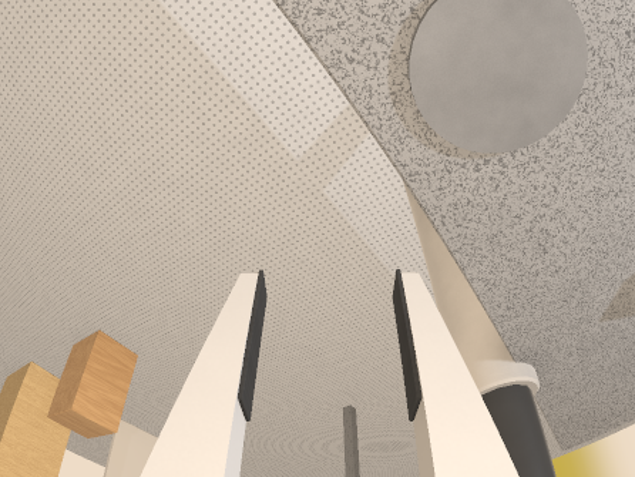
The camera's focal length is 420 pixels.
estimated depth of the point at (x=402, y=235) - 1409 mm.
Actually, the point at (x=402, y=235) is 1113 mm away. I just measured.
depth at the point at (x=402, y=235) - 1113 mm.
